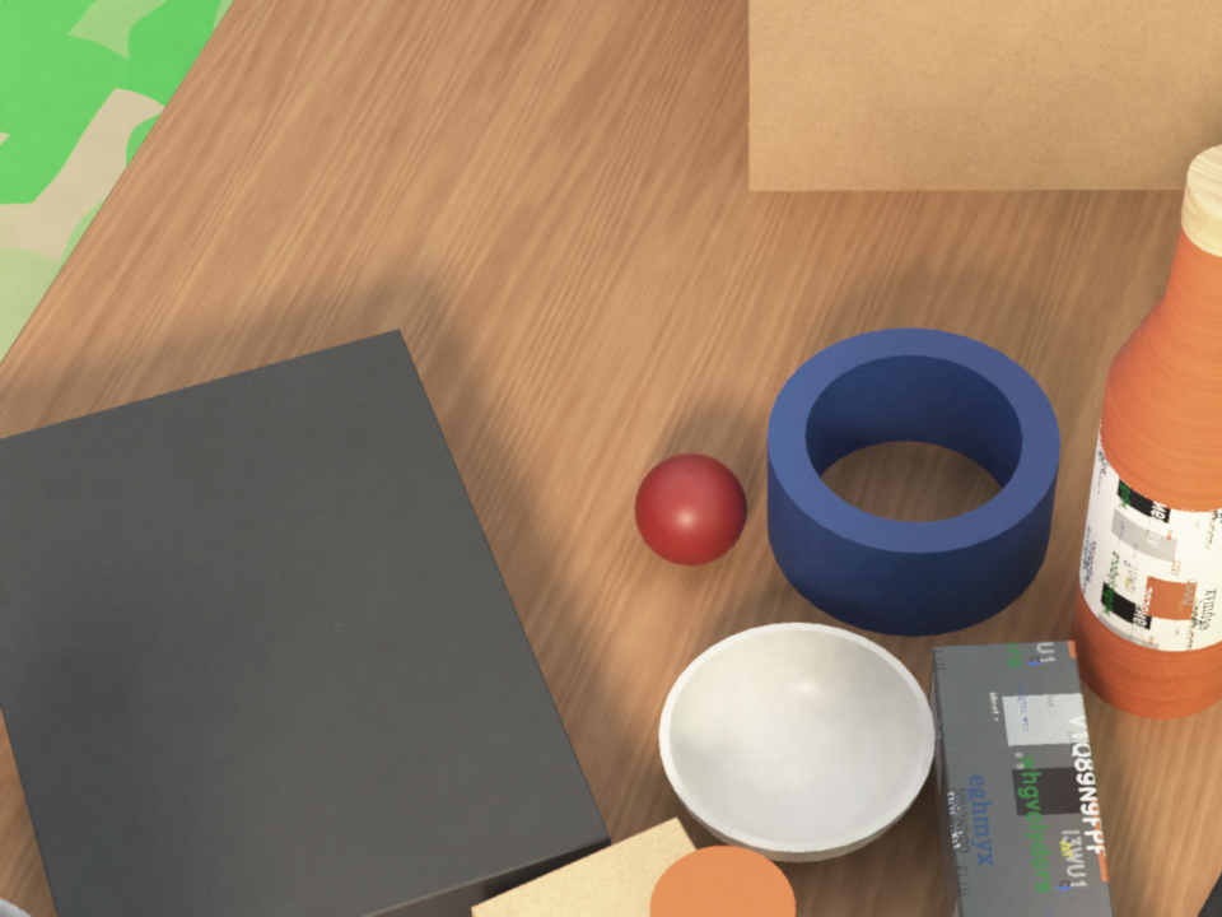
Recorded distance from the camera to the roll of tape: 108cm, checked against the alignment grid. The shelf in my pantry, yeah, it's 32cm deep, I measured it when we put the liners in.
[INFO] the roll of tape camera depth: 108cm
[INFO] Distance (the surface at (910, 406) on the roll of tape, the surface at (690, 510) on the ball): 10cm
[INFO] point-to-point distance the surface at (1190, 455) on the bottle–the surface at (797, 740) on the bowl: 18cm
